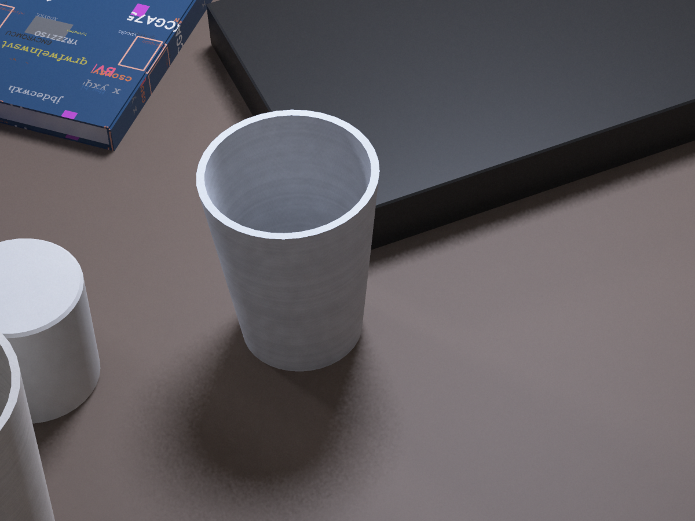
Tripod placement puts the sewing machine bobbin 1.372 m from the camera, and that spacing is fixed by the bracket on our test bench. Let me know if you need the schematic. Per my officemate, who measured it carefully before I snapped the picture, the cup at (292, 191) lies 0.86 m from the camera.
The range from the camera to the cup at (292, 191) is 0.86 m.
